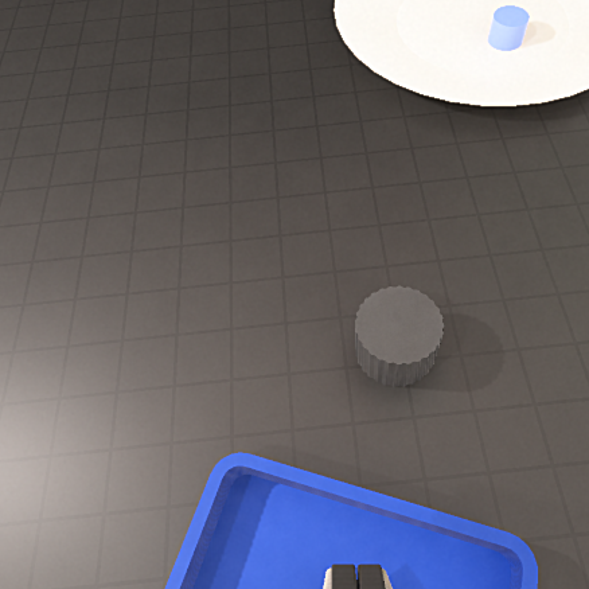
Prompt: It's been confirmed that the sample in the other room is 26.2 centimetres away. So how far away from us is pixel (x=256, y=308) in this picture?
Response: 32.6 centimetres

